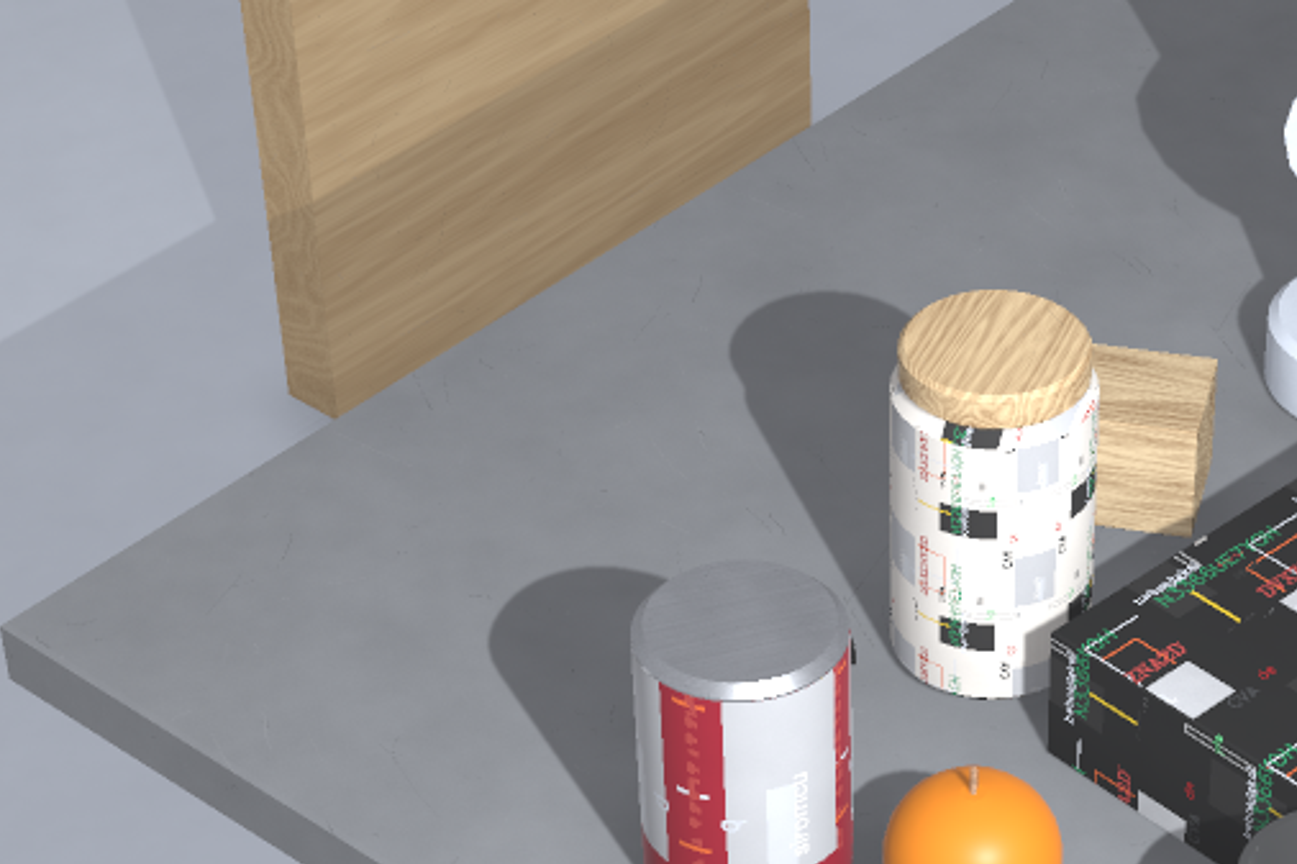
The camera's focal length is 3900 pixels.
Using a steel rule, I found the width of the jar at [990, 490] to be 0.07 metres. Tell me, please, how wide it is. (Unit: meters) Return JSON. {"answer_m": 0.07}
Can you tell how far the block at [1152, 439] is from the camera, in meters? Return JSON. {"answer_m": 1.42}
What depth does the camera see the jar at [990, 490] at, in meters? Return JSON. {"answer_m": 1.31}
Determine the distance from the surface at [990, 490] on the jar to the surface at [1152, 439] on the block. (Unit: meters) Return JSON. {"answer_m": 0.13}
